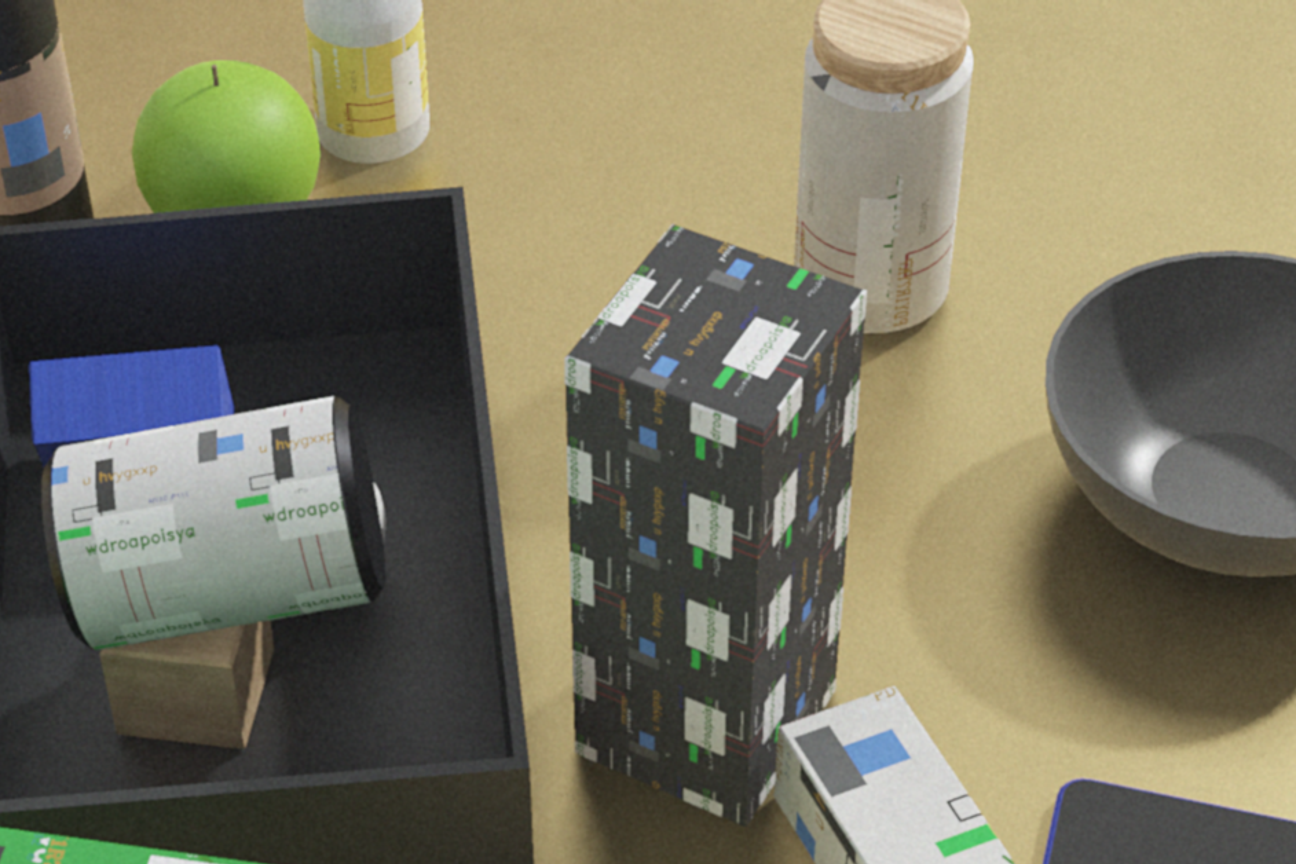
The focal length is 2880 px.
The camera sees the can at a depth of 990 millimeters.
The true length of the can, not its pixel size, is 115 millimeters.
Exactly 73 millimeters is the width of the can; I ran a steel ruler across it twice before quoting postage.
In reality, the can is 73 millimeters wide.
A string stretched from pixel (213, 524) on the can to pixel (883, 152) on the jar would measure 322 millimeters.
